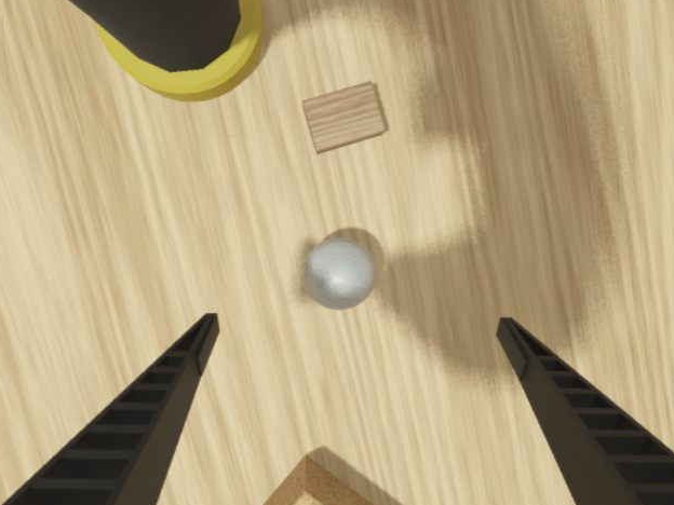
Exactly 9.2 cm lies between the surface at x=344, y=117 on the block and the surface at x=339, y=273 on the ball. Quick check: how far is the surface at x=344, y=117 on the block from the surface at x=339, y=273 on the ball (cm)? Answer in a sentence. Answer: In the real scene, the surface at x=344, y=117 on the block and the surface at x=339, y=273 on the ball are separated by 9.2 cm, point to point.
